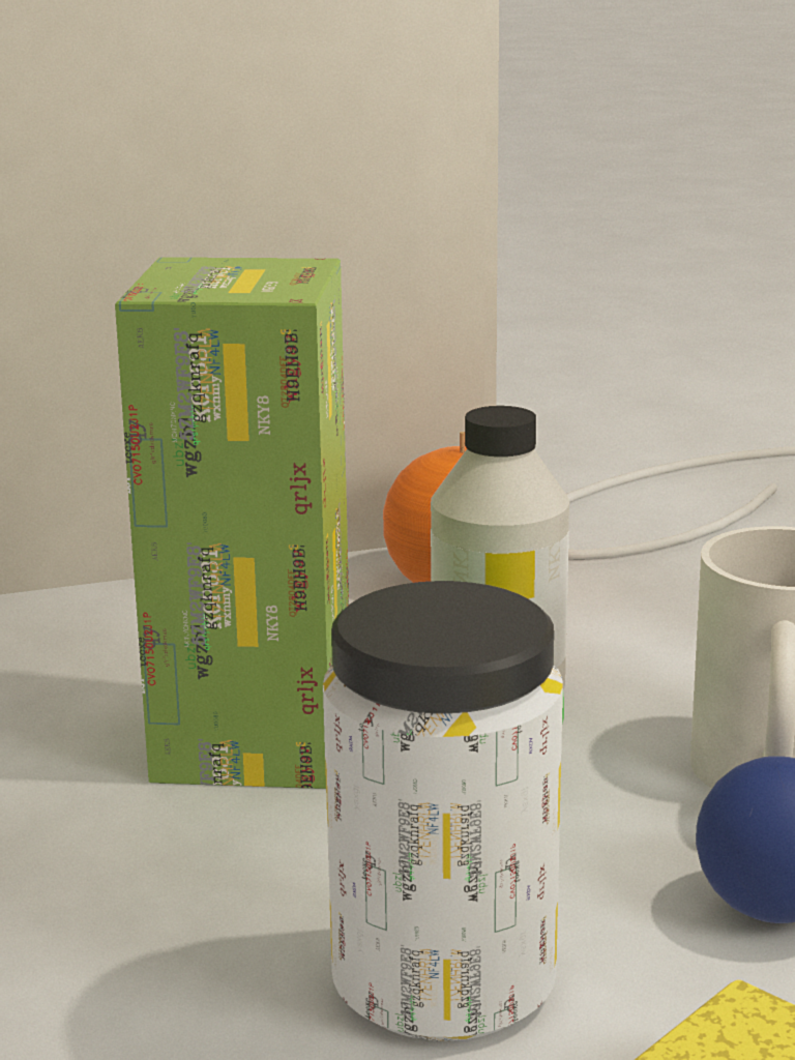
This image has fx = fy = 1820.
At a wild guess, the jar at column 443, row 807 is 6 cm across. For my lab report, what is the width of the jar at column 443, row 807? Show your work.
Depth ≈ 56.1 cm
Opposite edges: (327, 811), (559, 811)
Apparent span = 559 - 327 = 232 px
Actual span = depth · apparent span / focal length = 56.1 · 232 / 1820 = 7.2 cm
